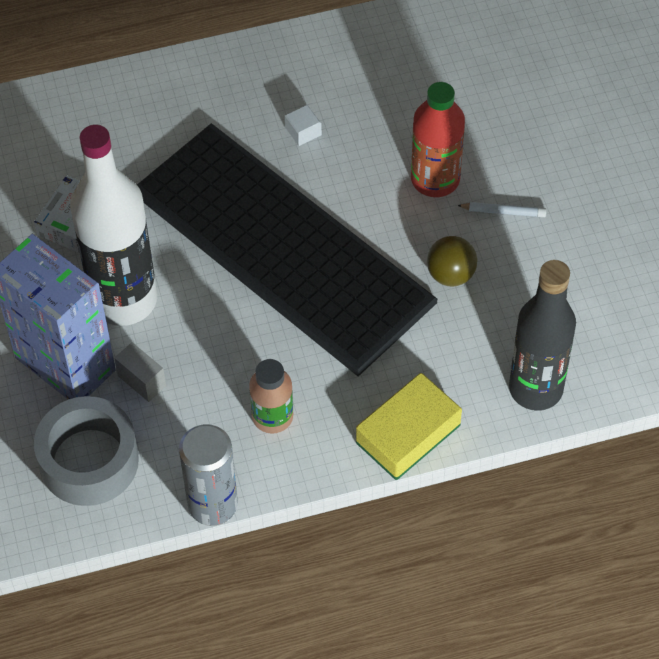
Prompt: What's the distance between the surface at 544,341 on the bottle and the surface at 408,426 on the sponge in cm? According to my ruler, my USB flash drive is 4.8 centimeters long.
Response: 18

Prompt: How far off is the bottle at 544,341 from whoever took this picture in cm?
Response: 204

